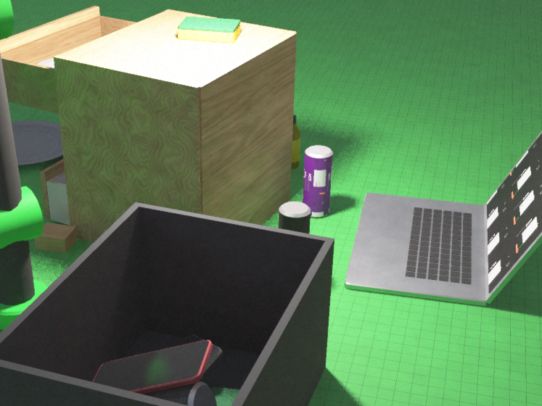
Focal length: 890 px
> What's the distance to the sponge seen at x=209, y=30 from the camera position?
Roughly 1.574 m.
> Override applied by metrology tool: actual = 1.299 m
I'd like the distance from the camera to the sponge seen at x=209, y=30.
1.299 m.
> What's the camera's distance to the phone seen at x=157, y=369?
Roughly 0.86 m.
